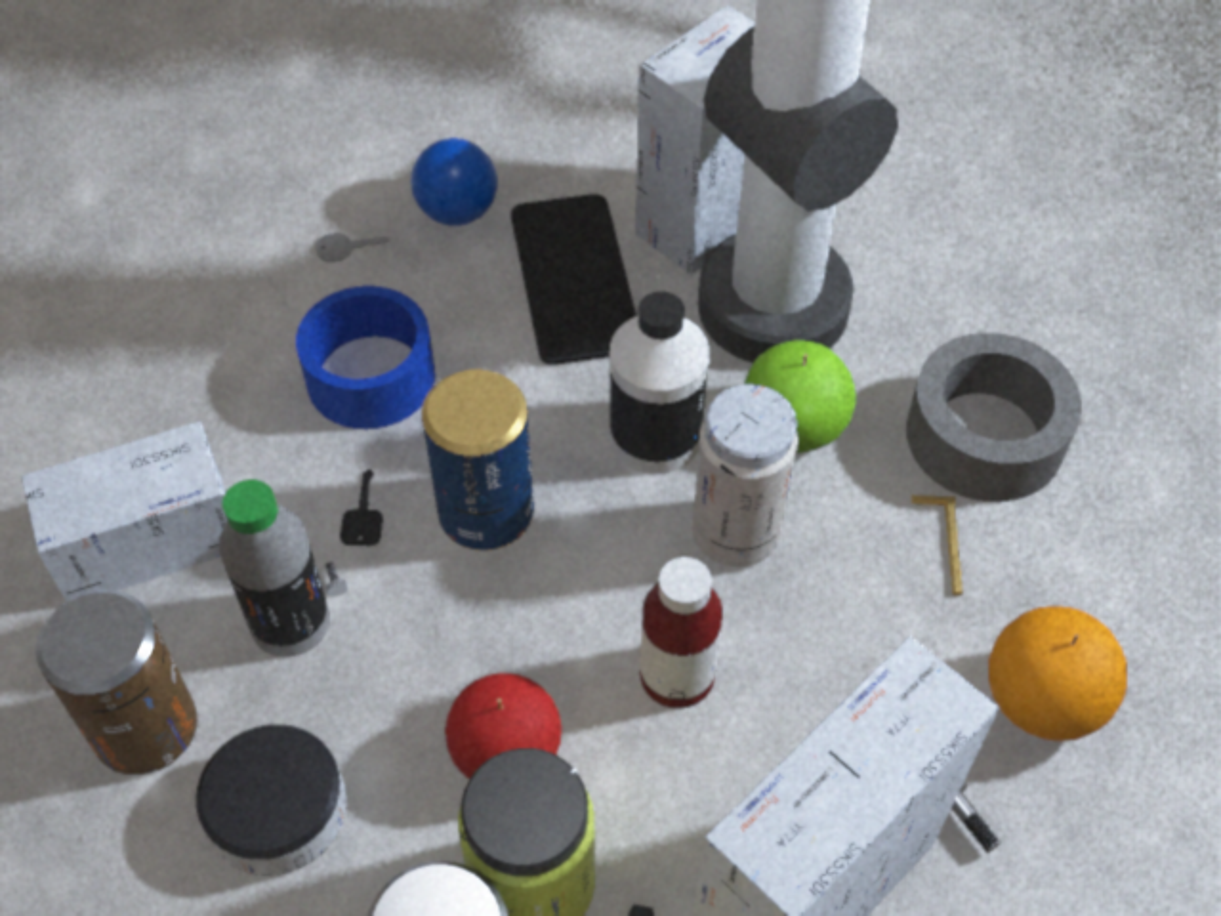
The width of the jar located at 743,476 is 5.7 cm.
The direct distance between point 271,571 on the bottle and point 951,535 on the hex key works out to 45.1 cm.
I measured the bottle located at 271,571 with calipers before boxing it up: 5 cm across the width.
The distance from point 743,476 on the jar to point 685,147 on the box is 27 cm.
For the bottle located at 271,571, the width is 5 cm.
